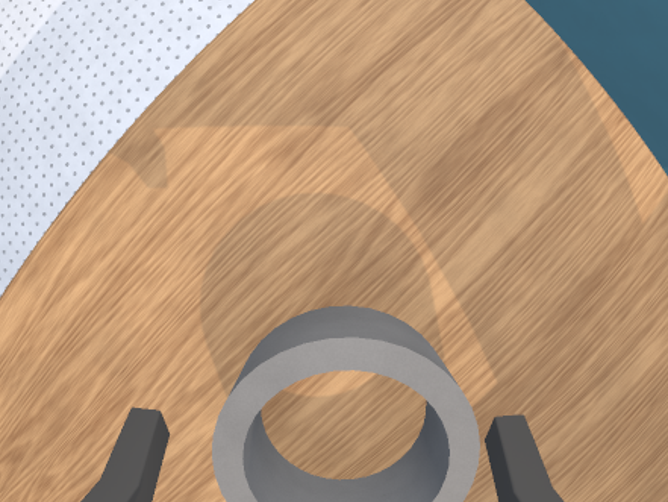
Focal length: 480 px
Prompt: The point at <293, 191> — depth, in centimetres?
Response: approximately 19.8 centimeters

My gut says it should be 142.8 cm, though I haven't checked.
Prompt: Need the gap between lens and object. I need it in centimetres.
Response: approximately 19.8 centimeters

